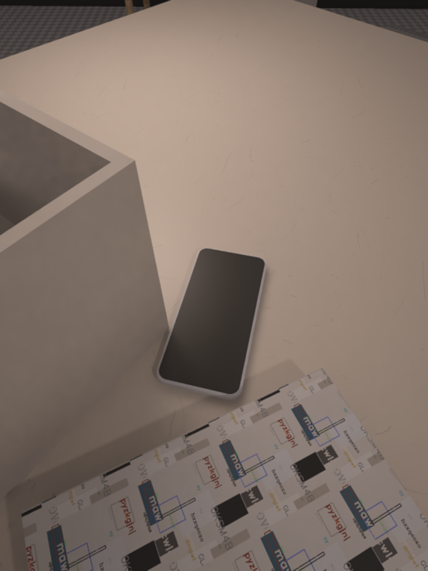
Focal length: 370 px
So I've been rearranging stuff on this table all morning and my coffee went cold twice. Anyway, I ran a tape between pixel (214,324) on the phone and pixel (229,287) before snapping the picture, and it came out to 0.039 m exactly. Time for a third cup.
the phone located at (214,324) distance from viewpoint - 0.297 m
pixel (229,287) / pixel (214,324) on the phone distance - 0.039 m
